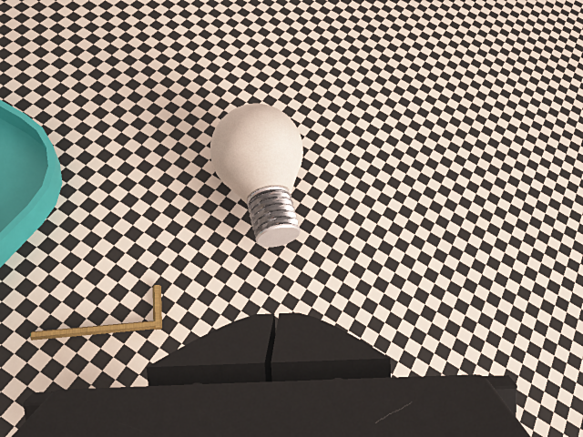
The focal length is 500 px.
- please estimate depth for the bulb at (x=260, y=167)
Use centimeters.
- Roughly 27.3 centimetres.
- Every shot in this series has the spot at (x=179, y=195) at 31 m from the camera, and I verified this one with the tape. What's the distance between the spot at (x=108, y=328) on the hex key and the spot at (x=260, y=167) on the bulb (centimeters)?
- Straight line: 11.5 centimetres.
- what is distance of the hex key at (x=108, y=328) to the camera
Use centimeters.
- 25.8 centimetres, roughly.
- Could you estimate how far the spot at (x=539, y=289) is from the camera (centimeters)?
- Looks like 31.9 centimetres.
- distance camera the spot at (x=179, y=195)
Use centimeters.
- It looks closer to 30.7 centimetres, so I'd double-check that 31 m.
